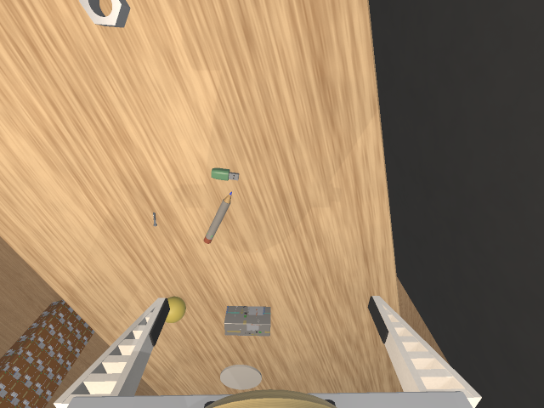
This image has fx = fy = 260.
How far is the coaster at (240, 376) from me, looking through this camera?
535 mm
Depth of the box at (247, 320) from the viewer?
413 mm
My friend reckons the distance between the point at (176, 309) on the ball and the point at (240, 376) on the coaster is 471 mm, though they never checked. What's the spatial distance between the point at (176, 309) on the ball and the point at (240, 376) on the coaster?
254 mm
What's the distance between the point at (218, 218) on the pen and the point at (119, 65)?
199 mm
